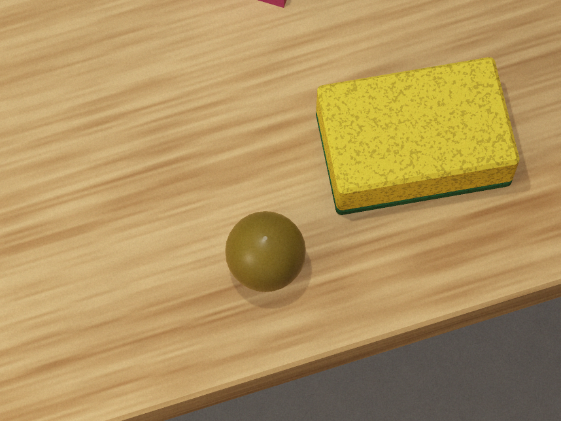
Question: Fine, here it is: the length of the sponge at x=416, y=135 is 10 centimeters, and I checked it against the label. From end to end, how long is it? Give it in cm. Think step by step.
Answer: Physical span = 10.0 cm (given)
So the length is 10.0 cm.
